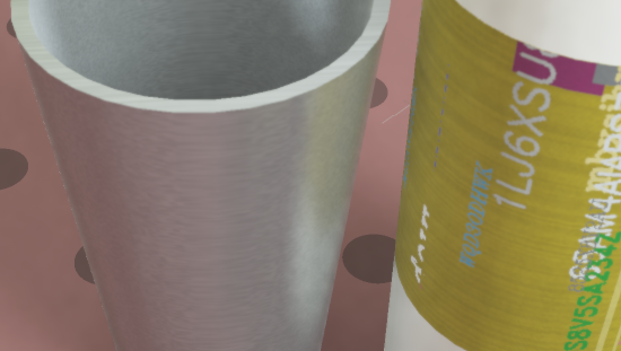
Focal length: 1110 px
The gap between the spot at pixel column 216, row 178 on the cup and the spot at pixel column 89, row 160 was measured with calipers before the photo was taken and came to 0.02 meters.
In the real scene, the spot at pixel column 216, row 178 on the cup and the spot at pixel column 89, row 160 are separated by 0.02 meters, point to point.
